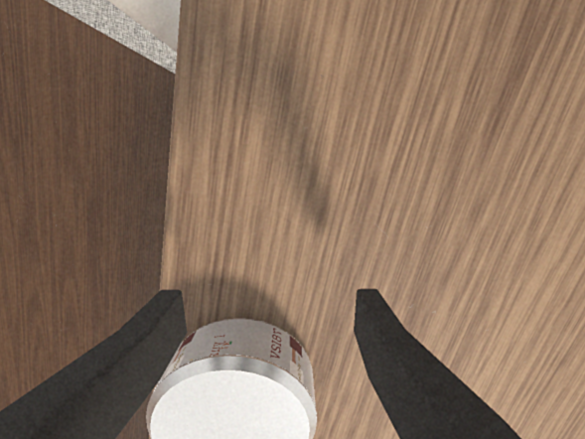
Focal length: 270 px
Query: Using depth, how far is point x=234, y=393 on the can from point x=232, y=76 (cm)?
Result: 14.4 centimetres
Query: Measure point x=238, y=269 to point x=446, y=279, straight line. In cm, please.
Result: I get 11.6 centimetres.
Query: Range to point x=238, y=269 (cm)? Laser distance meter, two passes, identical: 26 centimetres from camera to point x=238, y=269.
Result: It's 26 centimetres away.
